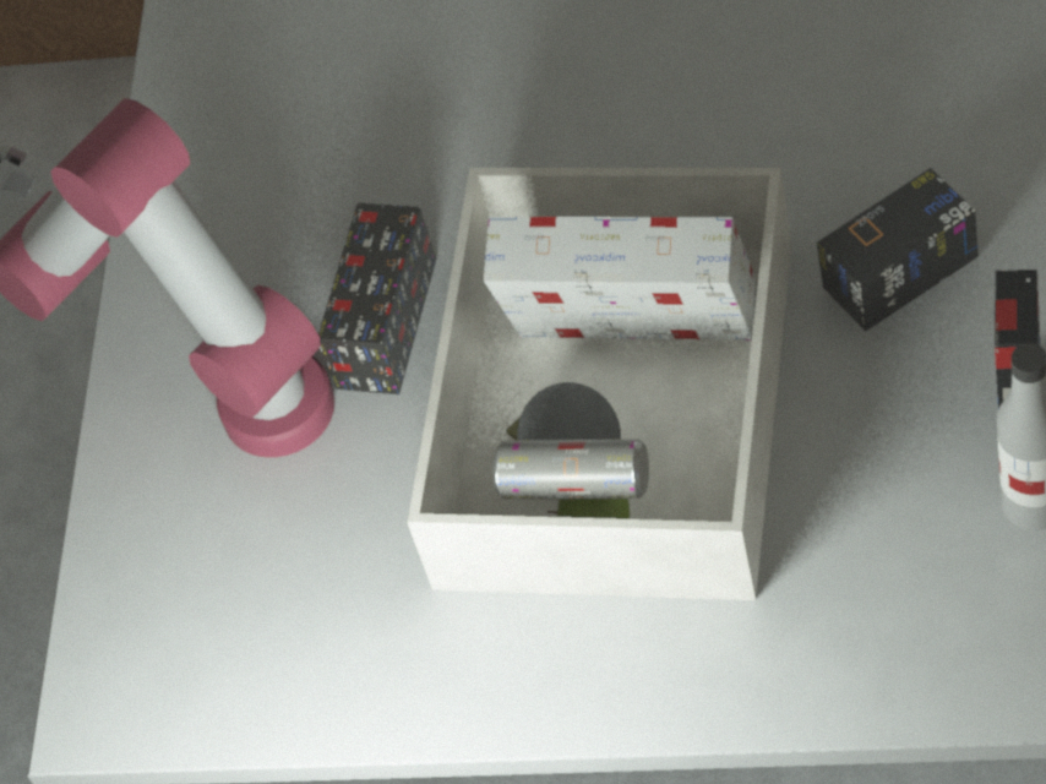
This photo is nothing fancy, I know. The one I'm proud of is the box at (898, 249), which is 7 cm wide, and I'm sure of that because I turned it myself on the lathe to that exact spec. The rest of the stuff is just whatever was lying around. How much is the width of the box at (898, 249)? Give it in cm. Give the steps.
Real span ≈ 7.0 cm (your figure)
No estimate is needed, so the answer is 7.0 cm.
